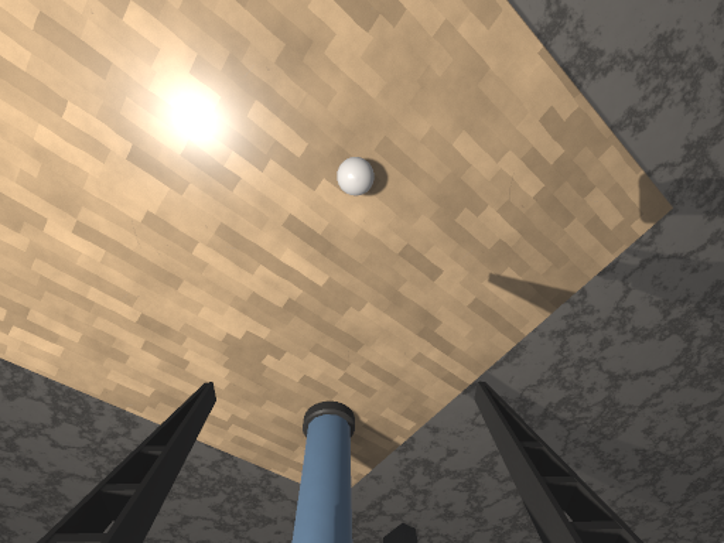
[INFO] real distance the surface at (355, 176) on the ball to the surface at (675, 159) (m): 1.697
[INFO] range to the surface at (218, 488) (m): 1.976
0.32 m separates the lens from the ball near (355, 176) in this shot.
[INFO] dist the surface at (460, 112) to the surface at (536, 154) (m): 0.111
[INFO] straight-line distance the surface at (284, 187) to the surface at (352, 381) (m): 0.32
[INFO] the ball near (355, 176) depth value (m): 0.32
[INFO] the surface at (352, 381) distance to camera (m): 0.488
